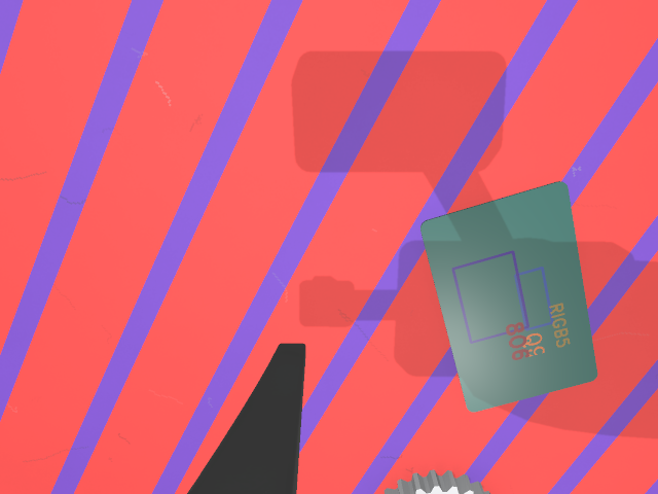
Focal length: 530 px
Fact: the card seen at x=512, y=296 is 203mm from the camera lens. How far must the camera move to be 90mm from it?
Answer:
113mm
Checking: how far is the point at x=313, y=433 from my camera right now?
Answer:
223mm
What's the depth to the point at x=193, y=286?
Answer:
200mm
